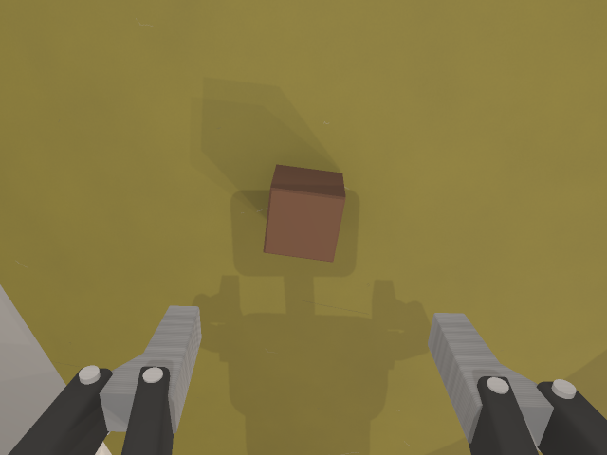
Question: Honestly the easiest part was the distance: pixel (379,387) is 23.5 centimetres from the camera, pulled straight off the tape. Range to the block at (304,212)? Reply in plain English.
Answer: Along the camera's viewing axis, the block at (304,212) is 16.2 centimetres out.

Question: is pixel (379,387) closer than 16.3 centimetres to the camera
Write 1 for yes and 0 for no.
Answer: 0

